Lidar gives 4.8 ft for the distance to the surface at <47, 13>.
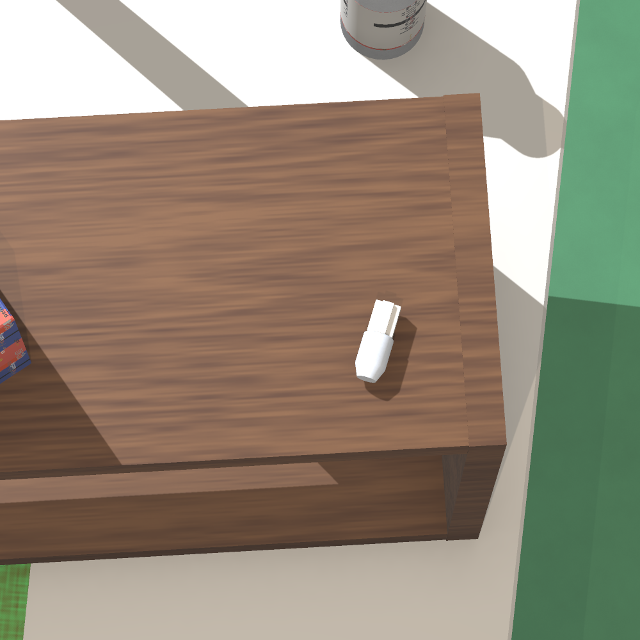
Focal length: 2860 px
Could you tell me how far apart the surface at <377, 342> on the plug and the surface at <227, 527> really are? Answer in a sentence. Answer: The straight-line distance between the surface at <377, 342> on the plug and the surface at <227, 527> is 0.7 ft.
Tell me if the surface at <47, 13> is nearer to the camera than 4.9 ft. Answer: yes
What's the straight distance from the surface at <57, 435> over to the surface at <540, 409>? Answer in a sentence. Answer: Between the surface at <57, 435> and the surface at <540, 409>, the distance is 3.4 ft.
